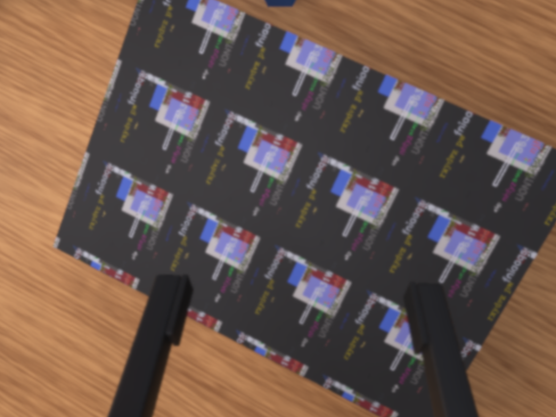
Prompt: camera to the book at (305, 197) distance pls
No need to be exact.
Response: approximately 19 cm

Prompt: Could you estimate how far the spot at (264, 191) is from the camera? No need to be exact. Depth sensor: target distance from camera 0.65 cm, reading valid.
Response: That 0.65 cm doesn't fit this picture. I'd estimate 20 cm.

